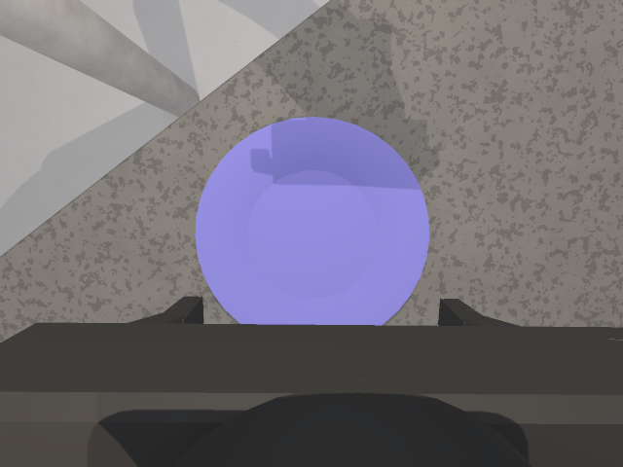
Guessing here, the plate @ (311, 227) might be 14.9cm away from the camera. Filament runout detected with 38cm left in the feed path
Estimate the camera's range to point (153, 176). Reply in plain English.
Roughly 36.2cm.
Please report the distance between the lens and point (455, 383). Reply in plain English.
About 5.4cm from the camera.
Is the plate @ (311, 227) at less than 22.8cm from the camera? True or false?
false
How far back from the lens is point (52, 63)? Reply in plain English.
97.5cm from the camera.
